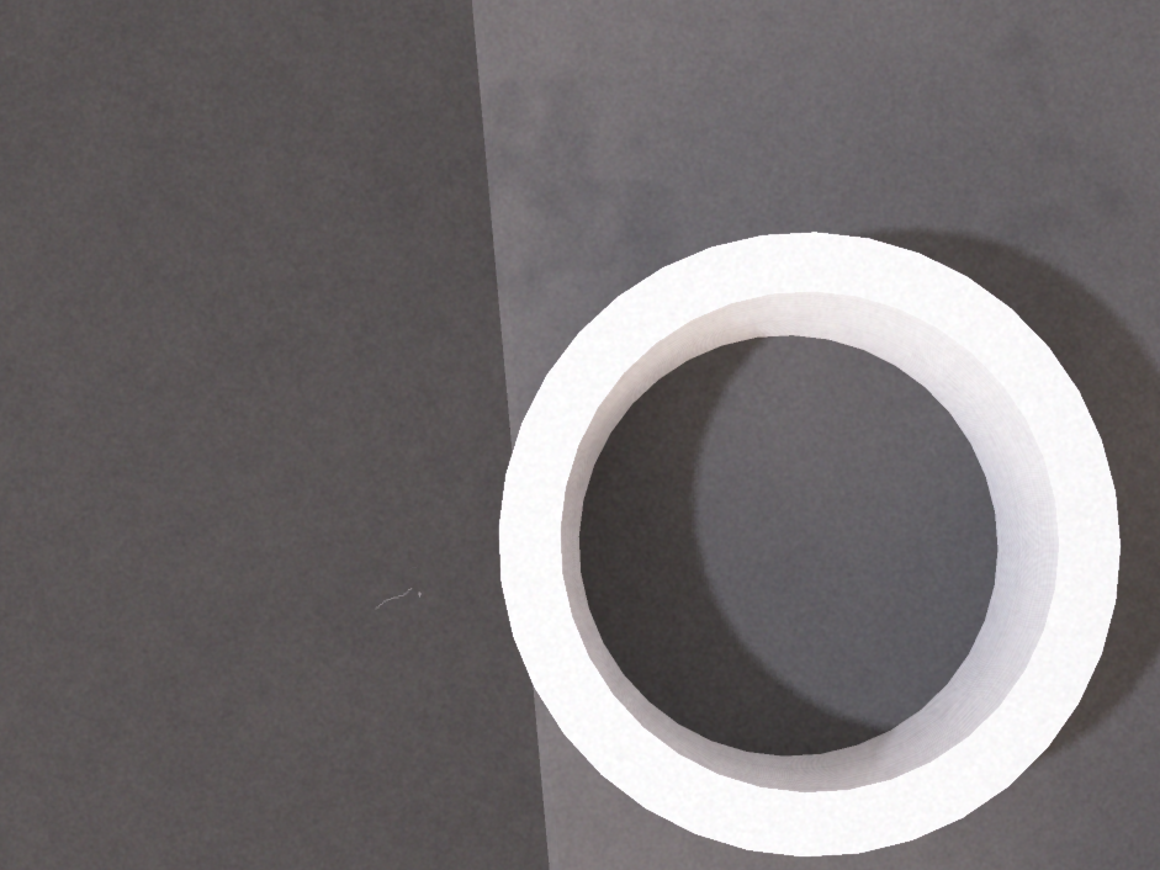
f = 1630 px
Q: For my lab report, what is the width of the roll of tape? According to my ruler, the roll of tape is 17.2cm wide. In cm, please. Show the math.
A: True size = 17.2 cm (from the question)
There's nothing to calculate: the width is 17.2 cm.
